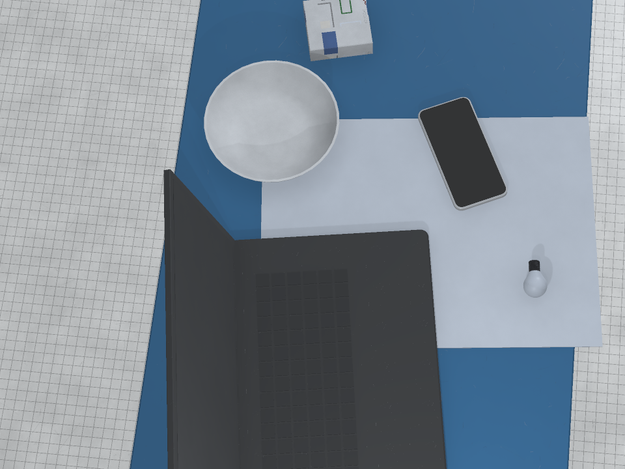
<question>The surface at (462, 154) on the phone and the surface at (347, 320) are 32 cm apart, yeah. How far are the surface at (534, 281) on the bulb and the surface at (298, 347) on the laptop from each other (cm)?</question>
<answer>36</answer>
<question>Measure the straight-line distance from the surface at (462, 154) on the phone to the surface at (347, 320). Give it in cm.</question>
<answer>32</answer>
